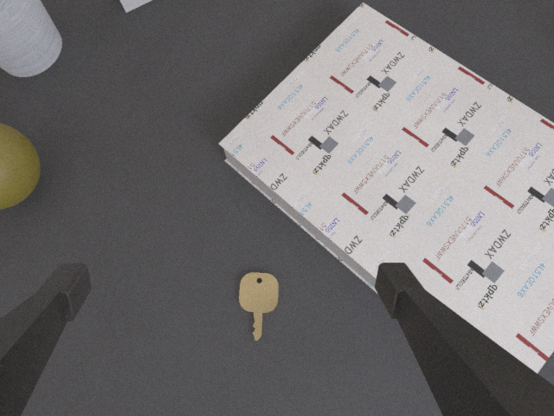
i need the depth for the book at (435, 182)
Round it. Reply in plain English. The z-distance from the camera to the book at (435, 182) is 26 centimeters.
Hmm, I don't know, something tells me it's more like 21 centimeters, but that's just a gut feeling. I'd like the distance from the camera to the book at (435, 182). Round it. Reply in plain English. The book at (435, 182) sits 26 centimeters from the camera.
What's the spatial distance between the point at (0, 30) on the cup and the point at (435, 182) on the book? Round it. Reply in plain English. A string stretched from the point at (0, 30) on the cup to the point at (435, 182) on the book would measure 34 centimeters.
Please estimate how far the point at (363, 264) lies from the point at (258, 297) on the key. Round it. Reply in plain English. The vector from the point at (258, 297) on the key to the point at (363, 264) has a length of 8 centimeters.
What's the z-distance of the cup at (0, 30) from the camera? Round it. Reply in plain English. The distance from the camera to the cup at (0, 30) is 27 centimeters.
